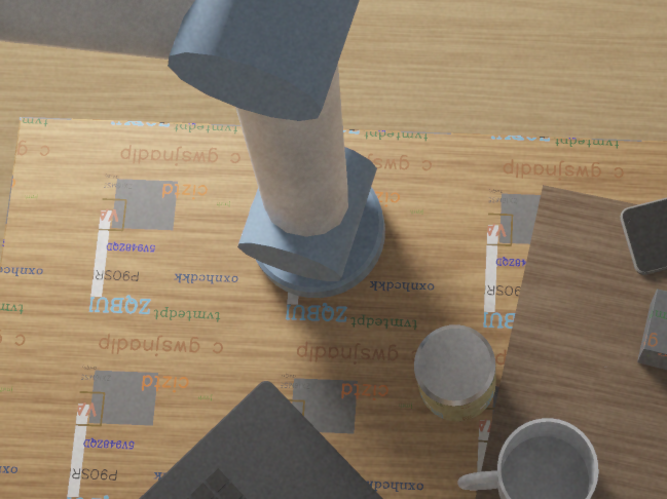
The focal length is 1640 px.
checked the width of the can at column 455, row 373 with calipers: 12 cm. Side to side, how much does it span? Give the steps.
Actual size ≈ 12.0 cm (as stated)
So the width is 12.0 cm.
